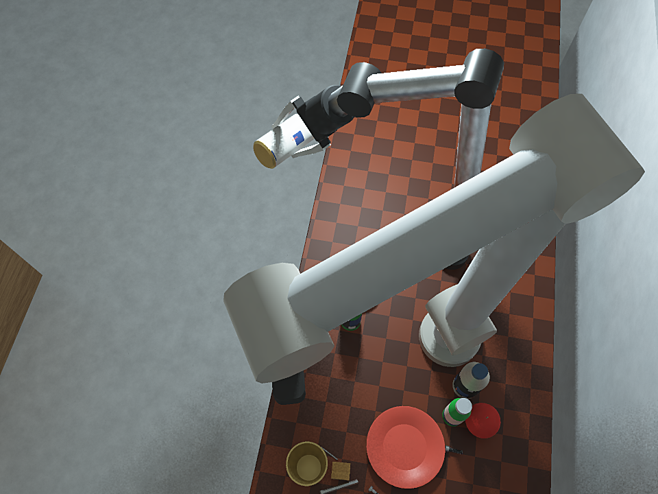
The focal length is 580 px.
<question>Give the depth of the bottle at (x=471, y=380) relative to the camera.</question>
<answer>116 centimeters.</answer>
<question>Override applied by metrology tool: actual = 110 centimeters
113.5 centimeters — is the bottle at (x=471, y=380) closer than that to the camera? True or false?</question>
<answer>True.</answer>
